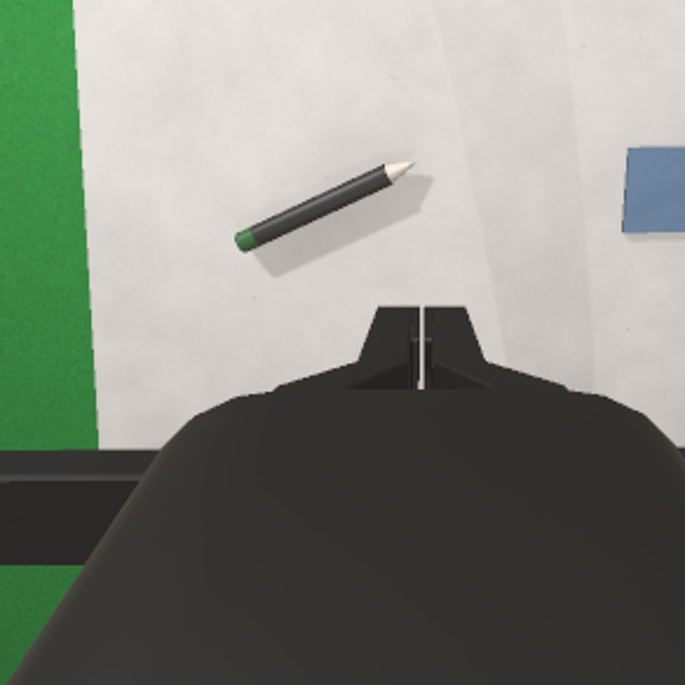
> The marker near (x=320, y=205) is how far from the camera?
around 405mm
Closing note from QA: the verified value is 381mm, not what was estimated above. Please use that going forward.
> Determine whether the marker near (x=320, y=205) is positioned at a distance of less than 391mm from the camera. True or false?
true
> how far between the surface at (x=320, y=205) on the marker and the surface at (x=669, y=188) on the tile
around 235mm
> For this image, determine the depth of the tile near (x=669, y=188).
around 352mm
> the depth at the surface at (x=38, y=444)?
around 1445mm
